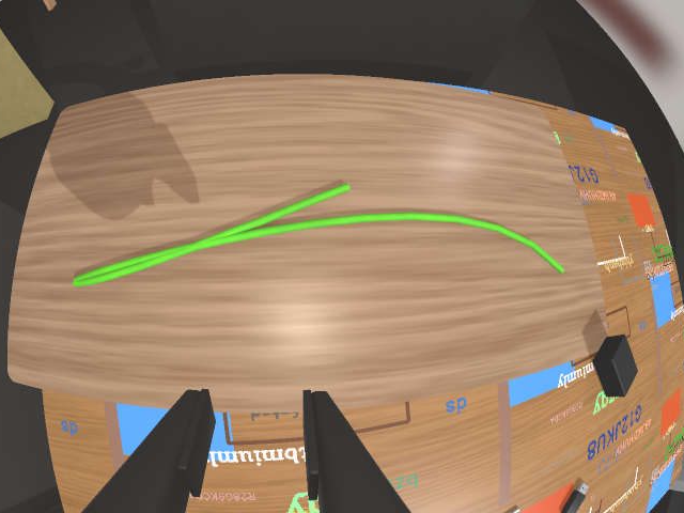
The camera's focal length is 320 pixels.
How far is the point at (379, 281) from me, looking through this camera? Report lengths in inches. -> 8.2 inches
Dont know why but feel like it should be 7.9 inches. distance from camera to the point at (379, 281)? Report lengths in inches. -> 8.2 inches
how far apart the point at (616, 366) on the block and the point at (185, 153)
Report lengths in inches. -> 15.9 inches
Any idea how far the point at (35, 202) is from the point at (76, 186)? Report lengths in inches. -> 2 inches
